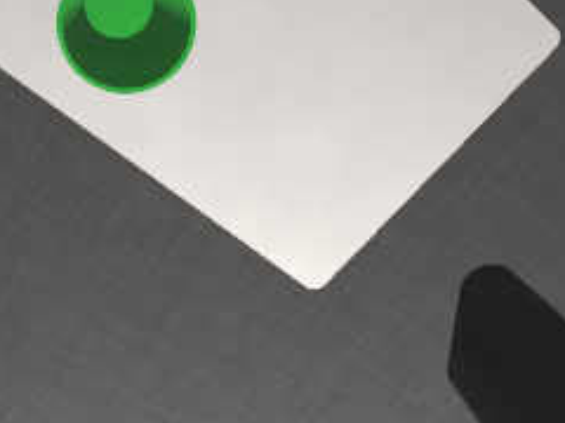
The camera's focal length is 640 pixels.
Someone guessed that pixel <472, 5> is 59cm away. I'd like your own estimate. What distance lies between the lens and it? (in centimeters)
approx. 48.9cm
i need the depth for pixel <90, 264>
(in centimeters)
approx. 49.1cm
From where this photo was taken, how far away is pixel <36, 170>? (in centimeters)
approx. 44.7cm
